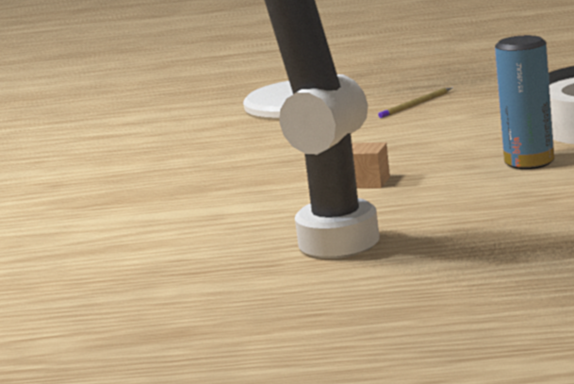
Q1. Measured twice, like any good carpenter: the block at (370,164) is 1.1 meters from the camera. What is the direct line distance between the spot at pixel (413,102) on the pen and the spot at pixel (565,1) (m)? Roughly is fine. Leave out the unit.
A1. 0.5

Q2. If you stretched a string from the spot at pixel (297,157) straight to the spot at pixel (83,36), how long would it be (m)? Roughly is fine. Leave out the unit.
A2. 0.8

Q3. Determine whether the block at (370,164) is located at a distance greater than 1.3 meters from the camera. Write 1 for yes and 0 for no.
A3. 0

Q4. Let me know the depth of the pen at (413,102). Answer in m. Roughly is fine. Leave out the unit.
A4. 1.3

